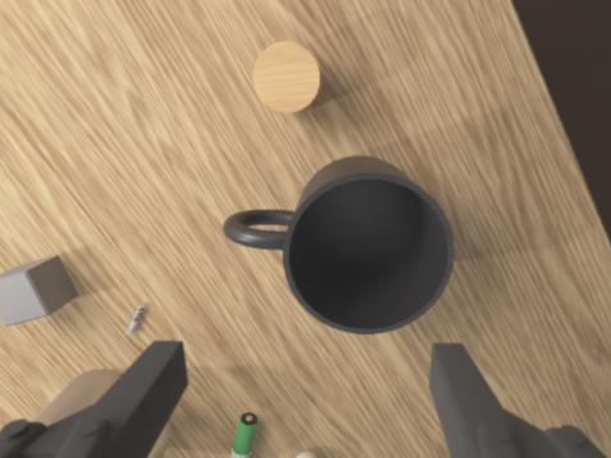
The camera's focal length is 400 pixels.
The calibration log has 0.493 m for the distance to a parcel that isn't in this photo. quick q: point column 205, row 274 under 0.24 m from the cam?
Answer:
no
